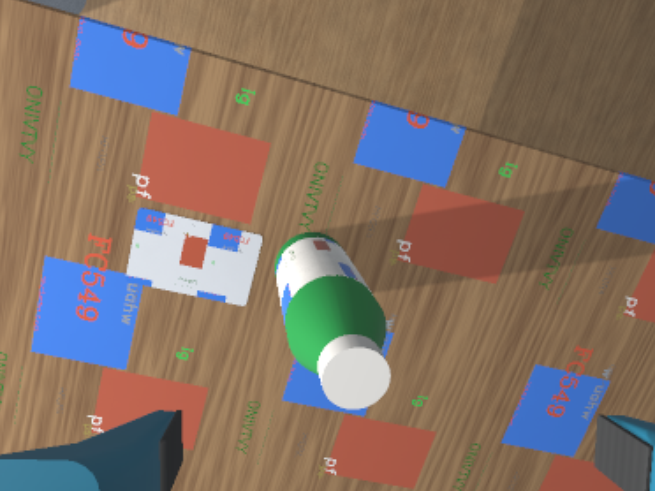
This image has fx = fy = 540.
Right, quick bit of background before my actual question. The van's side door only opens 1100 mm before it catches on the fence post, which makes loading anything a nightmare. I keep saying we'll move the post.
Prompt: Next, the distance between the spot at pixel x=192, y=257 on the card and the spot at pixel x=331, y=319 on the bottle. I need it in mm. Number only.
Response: 150

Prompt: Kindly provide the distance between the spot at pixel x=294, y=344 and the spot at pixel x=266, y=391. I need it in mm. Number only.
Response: 152

